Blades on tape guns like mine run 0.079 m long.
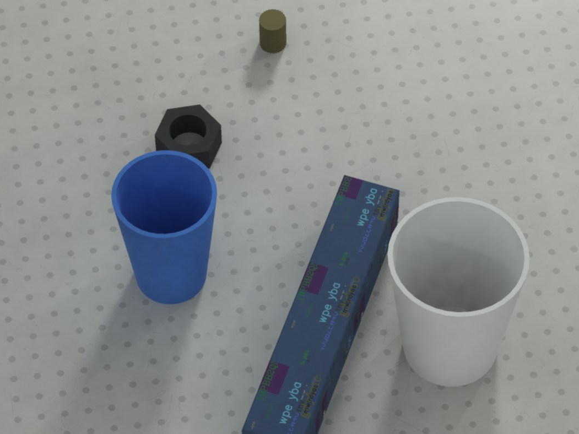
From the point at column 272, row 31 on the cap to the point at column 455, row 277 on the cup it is 0.23 m.
